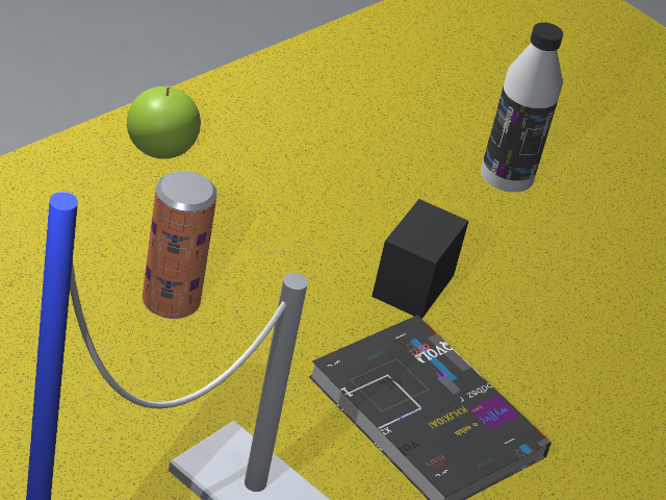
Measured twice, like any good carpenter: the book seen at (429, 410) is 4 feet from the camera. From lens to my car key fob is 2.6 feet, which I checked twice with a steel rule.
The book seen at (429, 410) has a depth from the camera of 4 feet.
